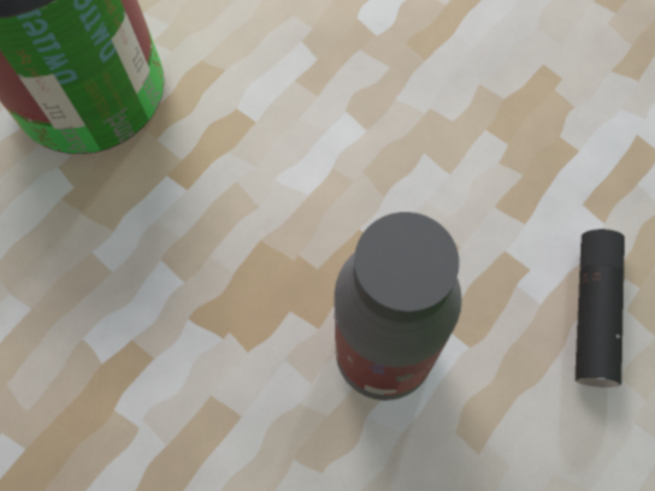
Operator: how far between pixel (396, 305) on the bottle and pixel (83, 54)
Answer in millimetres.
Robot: 168mm
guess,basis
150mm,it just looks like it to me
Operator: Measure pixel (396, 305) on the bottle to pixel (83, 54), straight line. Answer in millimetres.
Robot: 168mm
